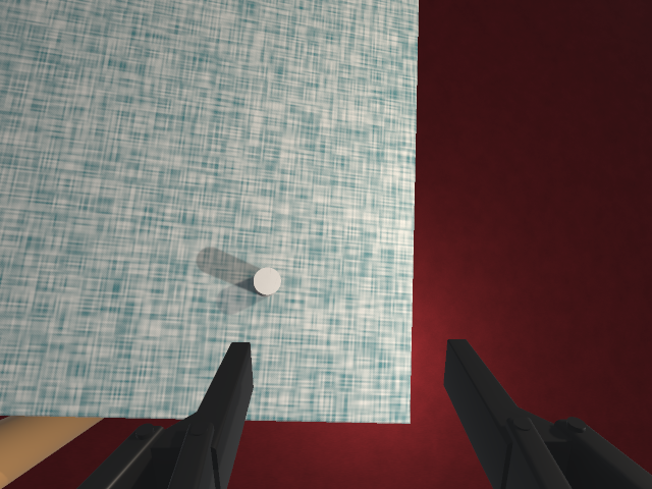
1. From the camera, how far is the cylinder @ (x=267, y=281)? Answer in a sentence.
Relative to the camera, the cylinder @ (x=267, y=281) sits at a depth of 16.3 inches.
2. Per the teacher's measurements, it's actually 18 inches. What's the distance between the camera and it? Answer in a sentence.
Relative to the camera, the cylinder @ (x=267, y=281) sits at a depth of 18 inches.
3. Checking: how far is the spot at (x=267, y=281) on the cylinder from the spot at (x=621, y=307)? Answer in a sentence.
Measured point to point, the spot at (x=267, y=281) on the cylinder and the spot at (x=621, y=307) are 67.2 inches apart.
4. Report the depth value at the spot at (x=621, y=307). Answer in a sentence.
The distance from the camera to the spot at (x=621, y=307) is 62.5 inches.
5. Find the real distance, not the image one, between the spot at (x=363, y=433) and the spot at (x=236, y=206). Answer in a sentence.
The Euclidean distance from the spot at (x=363, y=433) to the spot at (x=236, y=206) measures 42.4 inches.
